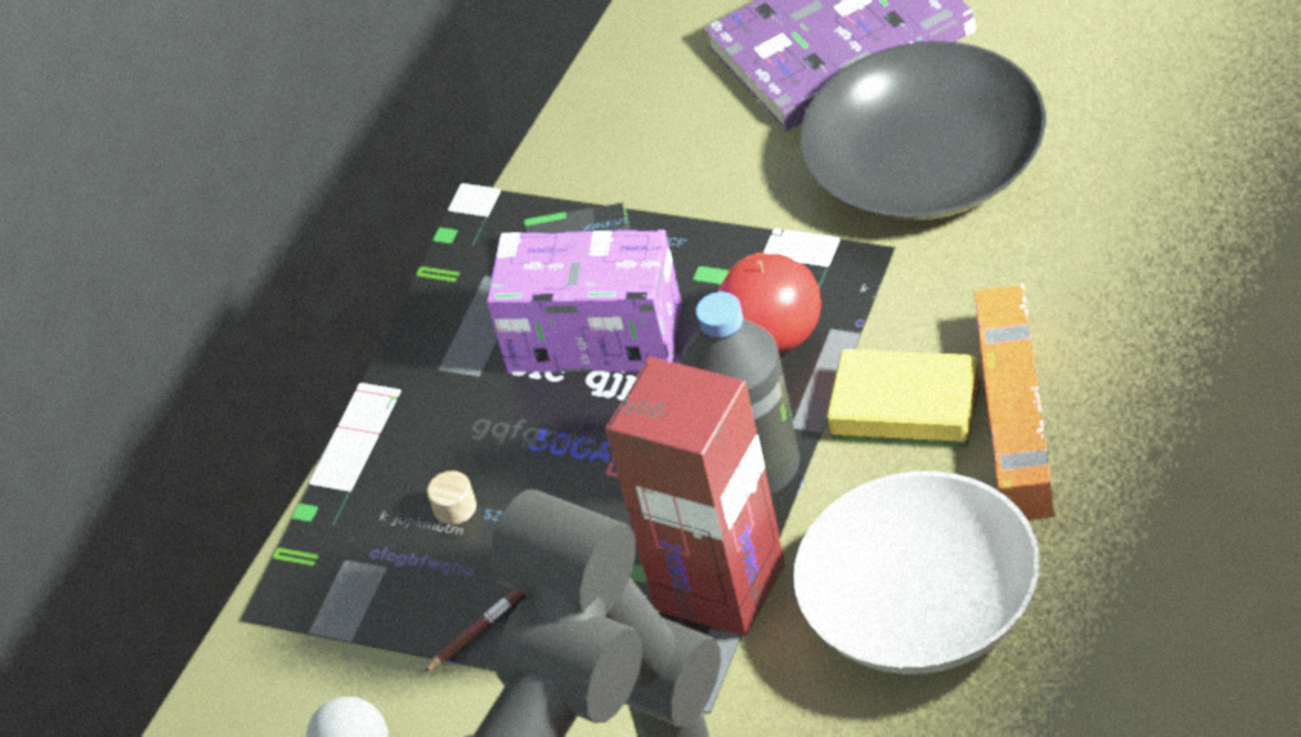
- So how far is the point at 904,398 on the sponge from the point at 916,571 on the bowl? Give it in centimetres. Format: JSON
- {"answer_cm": 14}
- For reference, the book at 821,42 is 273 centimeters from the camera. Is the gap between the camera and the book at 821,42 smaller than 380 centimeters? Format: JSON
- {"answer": true}
